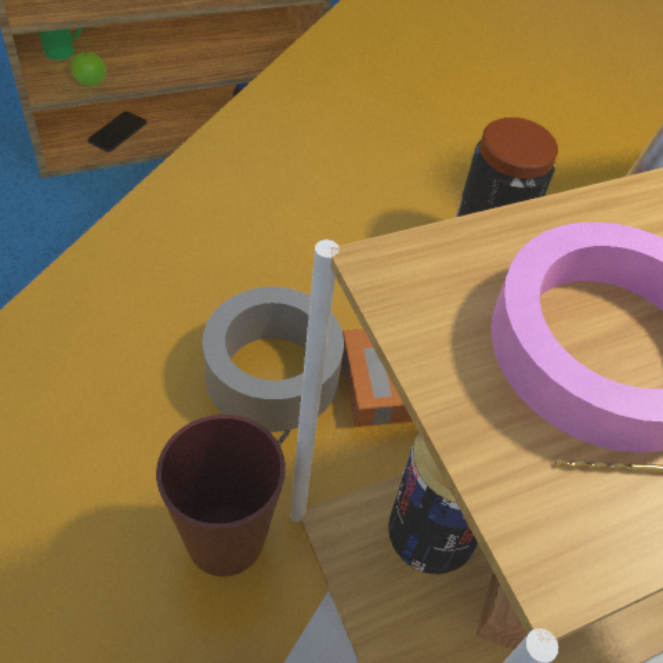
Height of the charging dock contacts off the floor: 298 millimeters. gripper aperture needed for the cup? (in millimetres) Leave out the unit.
75
